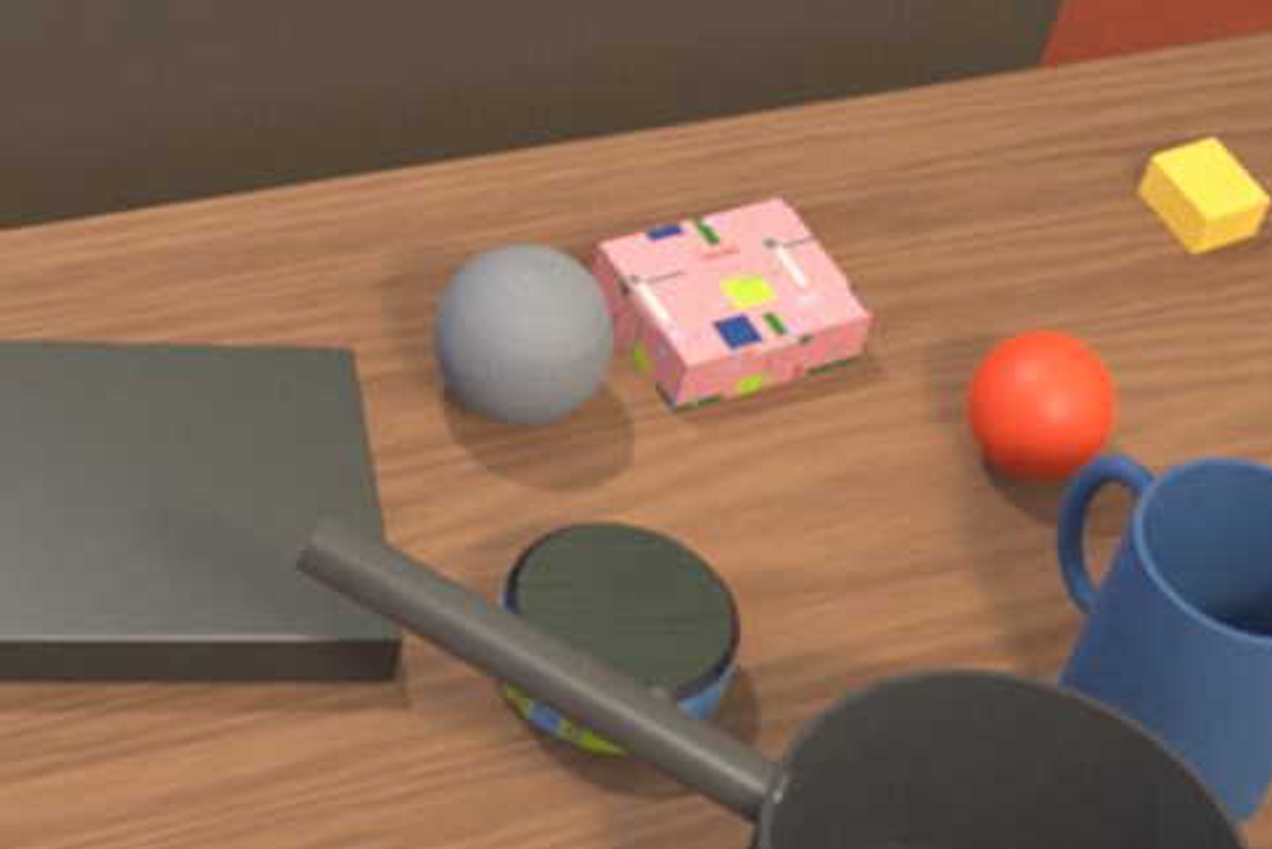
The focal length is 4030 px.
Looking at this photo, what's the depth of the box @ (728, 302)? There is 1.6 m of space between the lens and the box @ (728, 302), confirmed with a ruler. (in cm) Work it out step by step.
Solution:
Depth ~ 160.0 cm (from the question)
Answer: 160.0 cm
